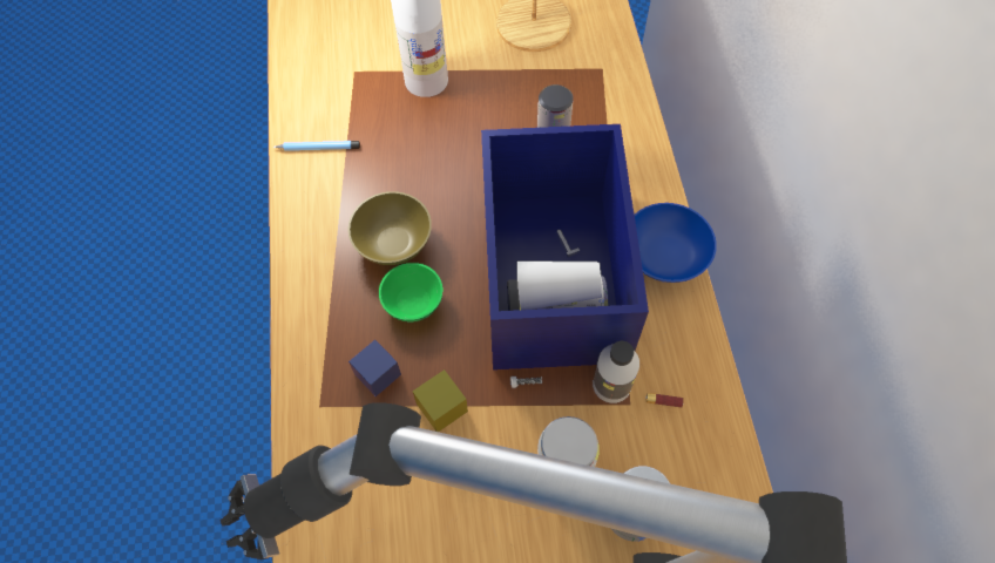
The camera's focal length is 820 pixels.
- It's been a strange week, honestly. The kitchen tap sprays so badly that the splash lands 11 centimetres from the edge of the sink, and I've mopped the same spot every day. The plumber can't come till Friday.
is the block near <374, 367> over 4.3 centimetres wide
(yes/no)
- yes
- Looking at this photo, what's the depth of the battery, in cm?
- 113.8 centimetres
